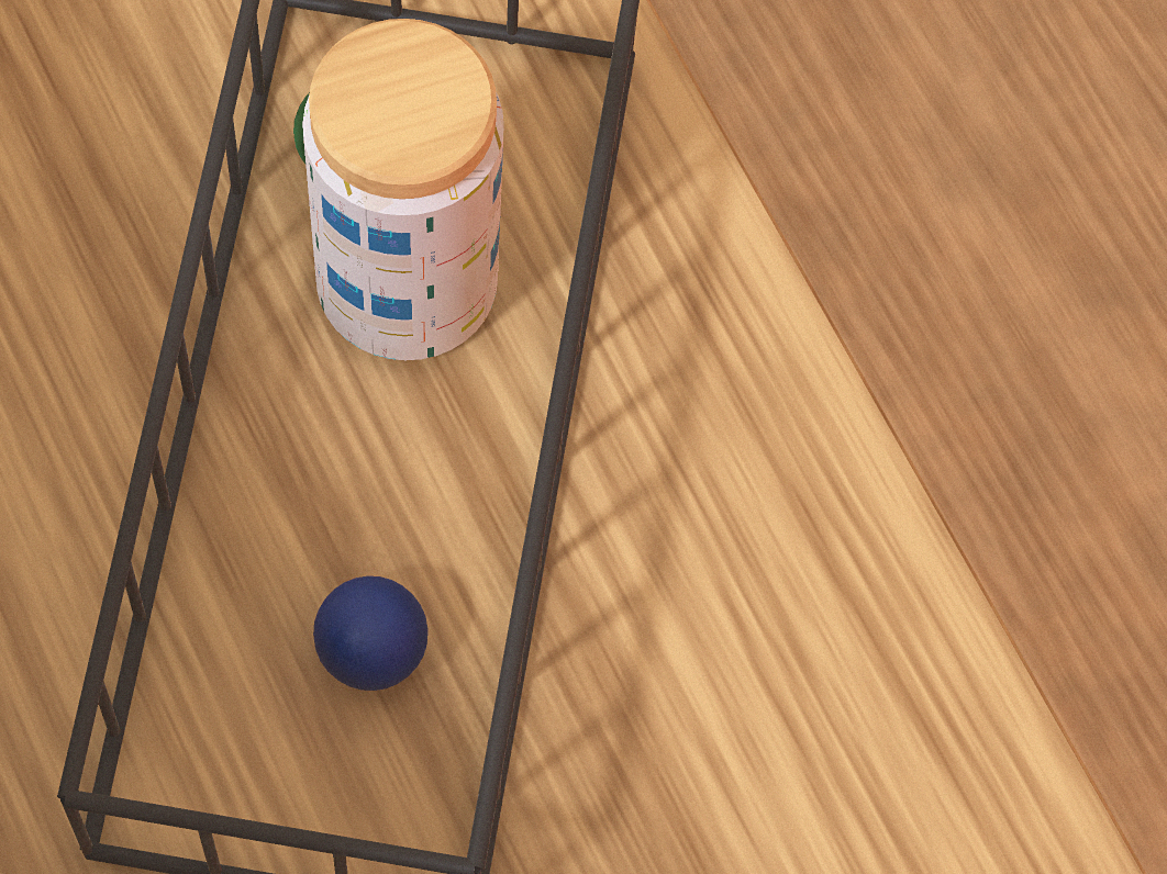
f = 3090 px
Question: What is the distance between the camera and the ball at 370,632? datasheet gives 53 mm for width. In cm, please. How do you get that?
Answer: True size ≈ 5.3 cm (as stated)
Endpoints: (313, 632), (426, 632)
Size in pixels = 426 - 313 = 113 px
Distance from the camera = focal length × true size / size in pixels = 3090 × 5.3 / 113 = 144.9 cm
